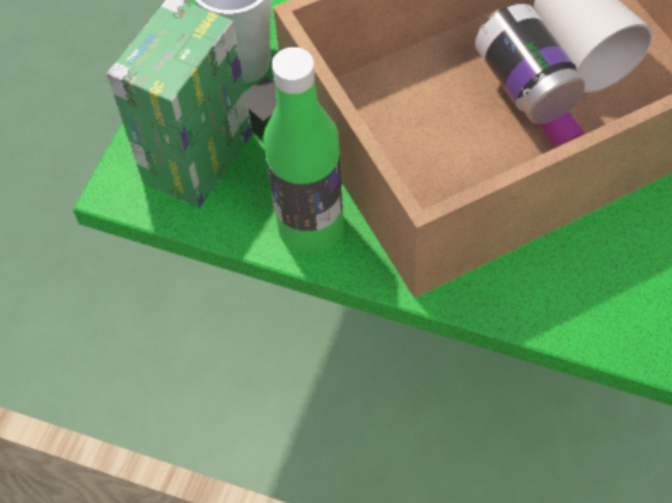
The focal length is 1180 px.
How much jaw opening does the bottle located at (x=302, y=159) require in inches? roughly 2.2 inches
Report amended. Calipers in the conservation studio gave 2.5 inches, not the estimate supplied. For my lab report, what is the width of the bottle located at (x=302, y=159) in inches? 2.5 inches
